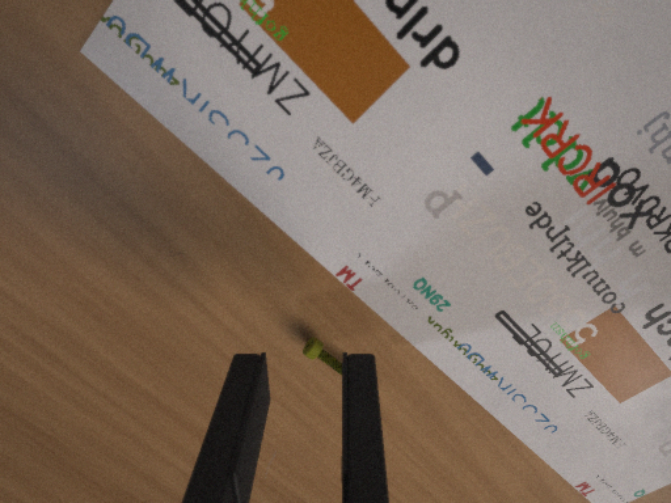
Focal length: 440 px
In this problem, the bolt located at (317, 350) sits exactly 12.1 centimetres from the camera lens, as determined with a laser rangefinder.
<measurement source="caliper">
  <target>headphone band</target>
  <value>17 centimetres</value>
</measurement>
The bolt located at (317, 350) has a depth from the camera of 12.1 centimetres.
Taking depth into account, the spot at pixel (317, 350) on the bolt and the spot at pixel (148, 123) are 7.1 centimetres apart.
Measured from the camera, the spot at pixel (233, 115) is 9.8 centimetres away.
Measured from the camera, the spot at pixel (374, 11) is 8.8 centimetres away.
